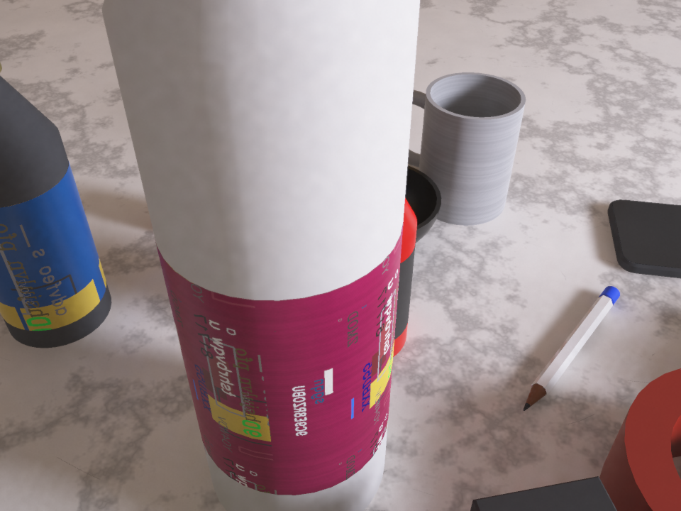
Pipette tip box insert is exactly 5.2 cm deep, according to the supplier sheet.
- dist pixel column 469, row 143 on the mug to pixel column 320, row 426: 24.8 cm.
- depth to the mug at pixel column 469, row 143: 44.1 cm.
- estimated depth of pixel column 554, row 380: 37.1 cm.
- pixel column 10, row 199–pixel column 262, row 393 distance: 17.9 cm.
